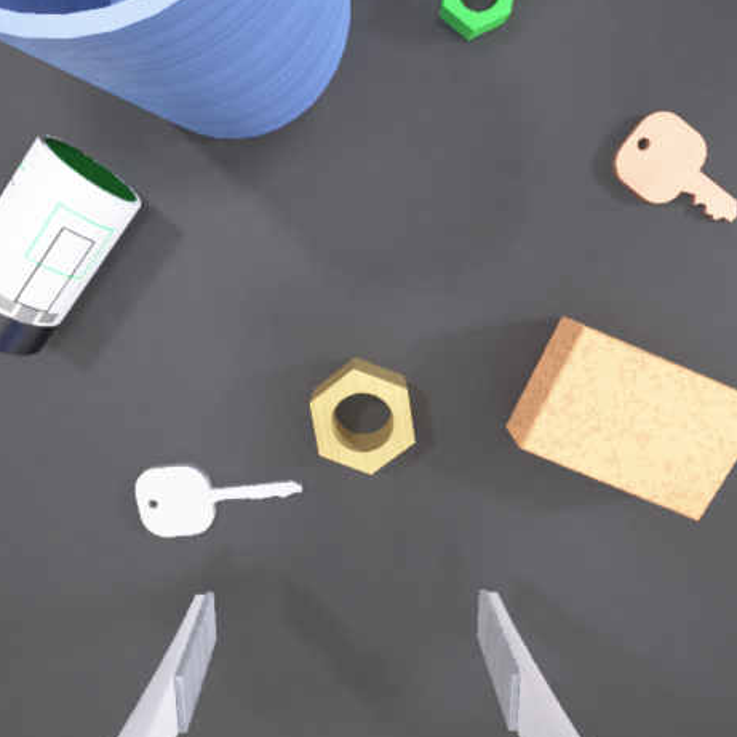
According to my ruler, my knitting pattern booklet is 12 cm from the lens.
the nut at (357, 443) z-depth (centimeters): 20.5
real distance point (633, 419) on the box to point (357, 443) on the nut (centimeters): 8.9
